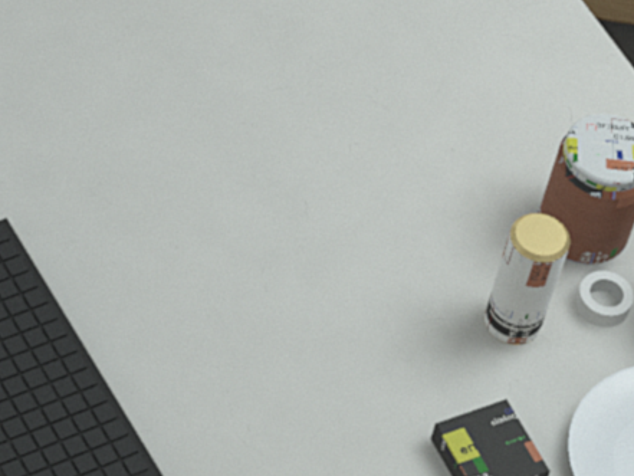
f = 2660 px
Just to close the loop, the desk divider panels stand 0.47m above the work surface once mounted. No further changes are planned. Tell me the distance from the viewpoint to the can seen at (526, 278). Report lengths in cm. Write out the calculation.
Real span ≈ 5.3 cm
Endpoints: (497, 269), (554, 288)
Apparent span = sqrt((554 - 497)^2 + (288 - 269)^2) = 60 px
Depth = focal length * real span / apparent span = 2660 * 5.3 / 60 = 235.0 cm
